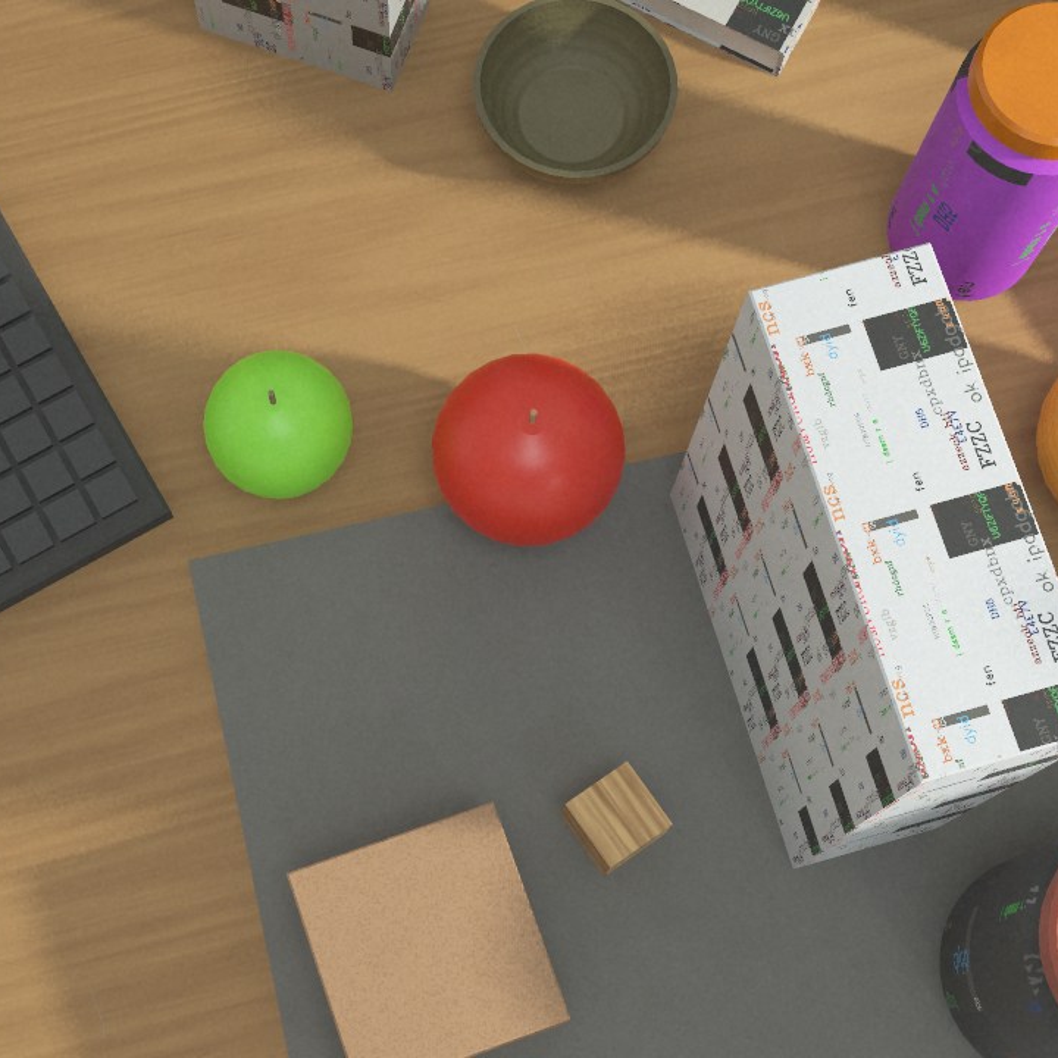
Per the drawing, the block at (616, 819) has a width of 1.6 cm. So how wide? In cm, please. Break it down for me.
True span ≈ 1.6 cm (from the question)
Answer: 1.6 cm
